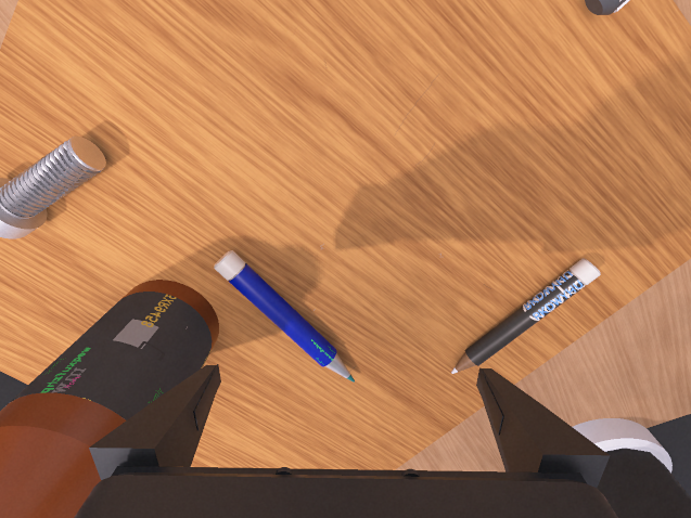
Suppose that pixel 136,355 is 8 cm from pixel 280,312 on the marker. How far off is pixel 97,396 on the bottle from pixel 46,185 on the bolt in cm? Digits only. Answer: 11
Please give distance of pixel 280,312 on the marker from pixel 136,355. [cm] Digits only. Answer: 8
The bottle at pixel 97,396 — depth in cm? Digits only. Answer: 15.4
